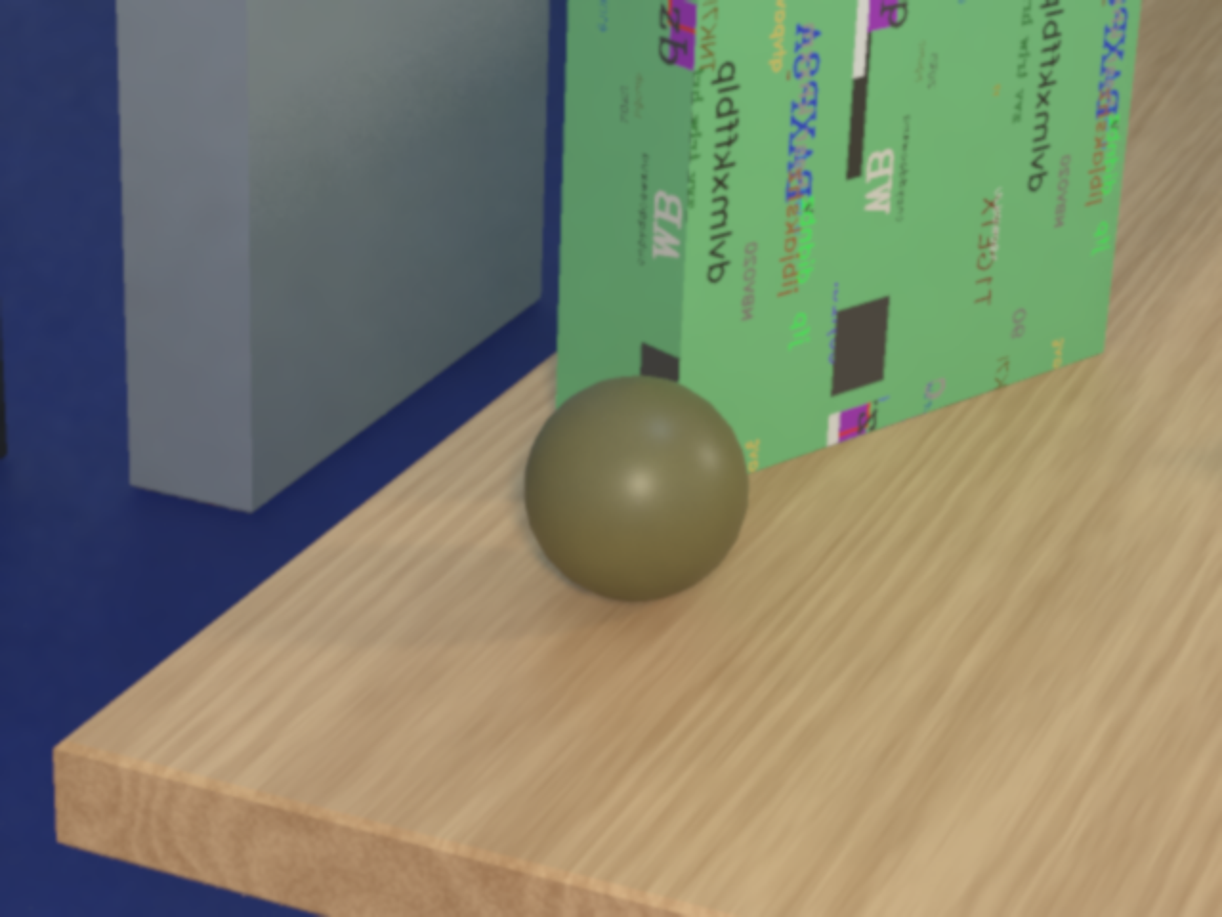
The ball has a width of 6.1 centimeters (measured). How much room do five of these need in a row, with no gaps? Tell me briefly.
That comes to 30.5 centimeters.
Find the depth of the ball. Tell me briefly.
The distance from the camera to the ball is 83.1 centimeters.
